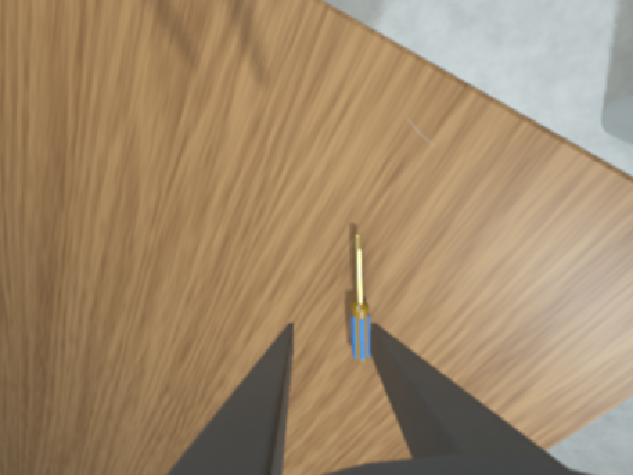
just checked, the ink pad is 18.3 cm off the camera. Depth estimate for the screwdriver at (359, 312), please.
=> It's 27.4 cm away.
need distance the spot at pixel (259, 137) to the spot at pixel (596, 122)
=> roughly 94.3 cm
